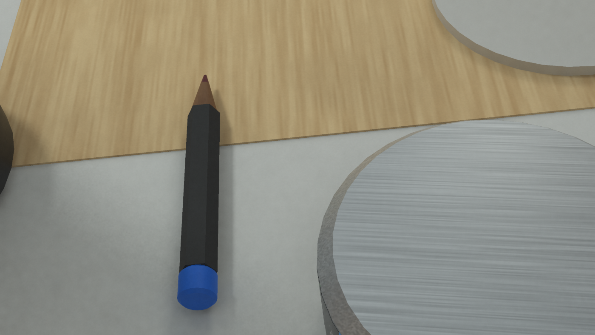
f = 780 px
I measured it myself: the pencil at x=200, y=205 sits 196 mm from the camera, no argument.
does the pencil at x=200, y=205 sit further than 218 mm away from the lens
No
